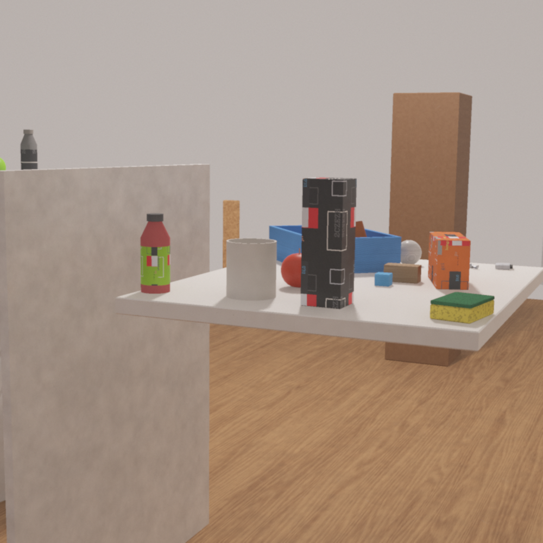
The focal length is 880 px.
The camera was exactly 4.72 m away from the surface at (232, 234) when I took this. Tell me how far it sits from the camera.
4.72 m

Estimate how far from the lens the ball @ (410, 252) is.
~1.74 m

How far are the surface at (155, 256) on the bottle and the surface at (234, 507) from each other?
~1.08 m

